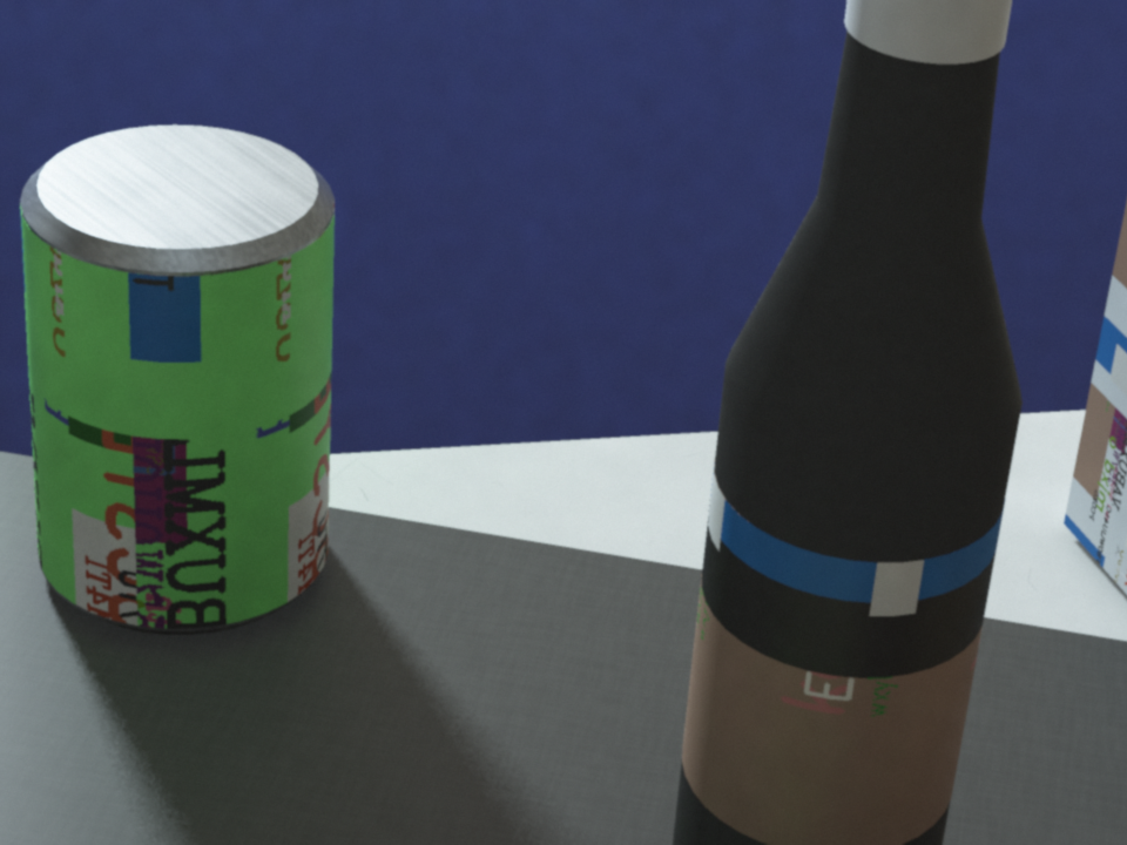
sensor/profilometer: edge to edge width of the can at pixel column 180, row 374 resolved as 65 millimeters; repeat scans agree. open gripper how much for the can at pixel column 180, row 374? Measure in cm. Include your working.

Real size = 6.5 cm, as given
There's nothing to calculate: the width is 6.5 cm.
